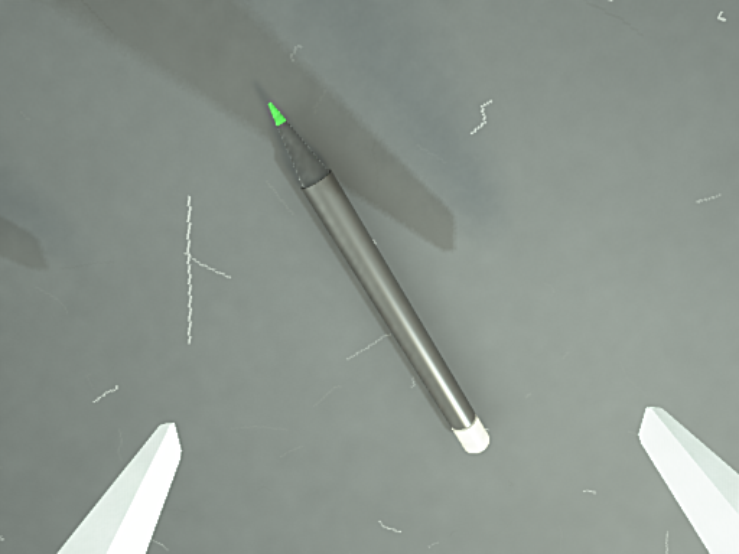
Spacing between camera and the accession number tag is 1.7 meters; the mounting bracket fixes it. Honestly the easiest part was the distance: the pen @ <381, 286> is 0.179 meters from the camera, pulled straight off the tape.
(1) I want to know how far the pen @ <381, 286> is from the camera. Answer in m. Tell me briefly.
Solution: Using the given value, 0.179 meters.
